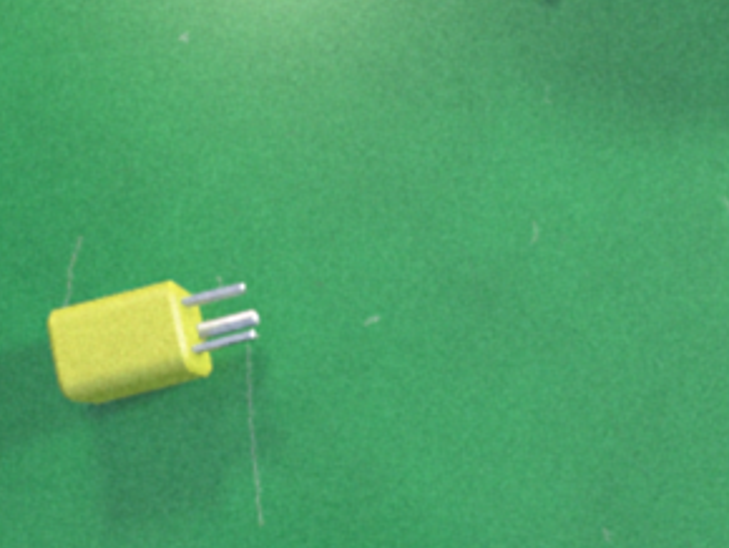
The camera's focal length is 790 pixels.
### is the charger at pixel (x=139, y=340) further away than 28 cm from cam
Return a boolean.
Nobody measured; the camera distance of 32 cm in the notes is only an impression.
false

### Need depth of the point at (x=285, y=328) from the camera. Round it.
22 cm

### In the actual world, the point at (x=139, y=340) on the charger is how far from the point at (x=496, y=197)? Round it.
11 cm

